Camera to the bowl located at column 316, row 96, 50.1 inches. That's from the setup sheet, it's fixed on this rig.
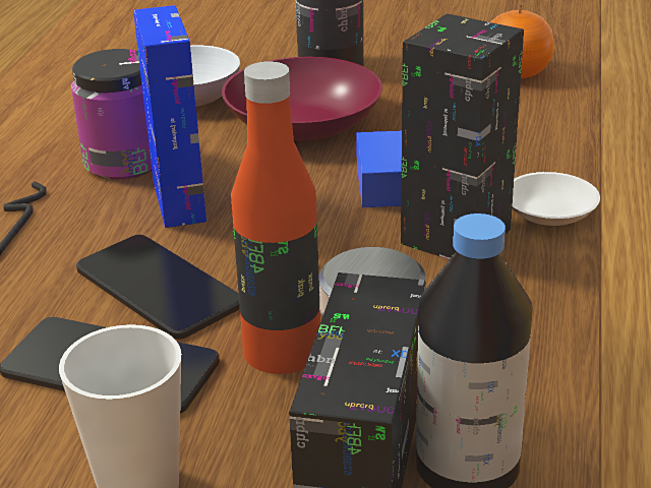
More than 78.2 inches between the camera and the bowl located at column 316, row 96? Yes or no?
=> no
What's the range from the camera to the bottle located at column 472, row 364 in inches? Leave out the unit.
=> 27.5
